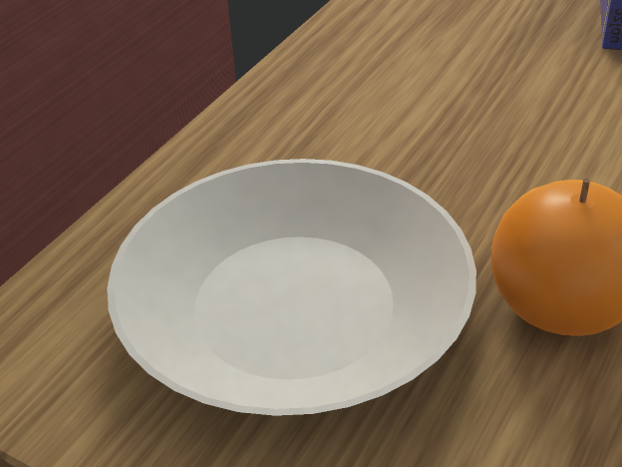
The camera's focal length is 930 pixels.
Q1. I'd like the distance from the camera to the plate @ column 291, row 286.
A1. 412 mm.

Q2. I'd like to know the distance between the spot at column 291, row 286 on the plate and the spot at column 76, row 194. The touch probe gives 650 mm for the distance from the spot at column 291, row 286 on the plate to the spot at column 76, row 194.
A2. 650 mm.

